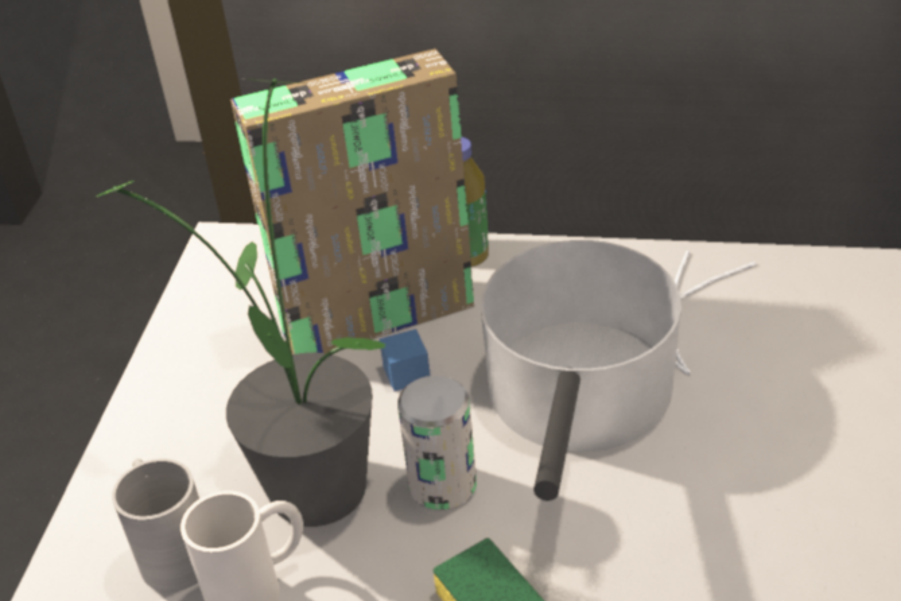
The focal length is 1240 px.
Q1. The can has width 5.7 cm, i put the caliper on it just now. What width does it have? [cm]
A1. 5.7 centimetres

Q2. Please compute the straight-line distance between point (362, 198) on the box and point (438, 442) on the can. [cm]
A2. 25.1 centimetres

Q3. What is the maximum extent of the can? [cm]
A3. 11.9 centimetres

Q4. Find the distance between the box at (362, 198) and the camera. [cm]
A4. 111.7 centimetres

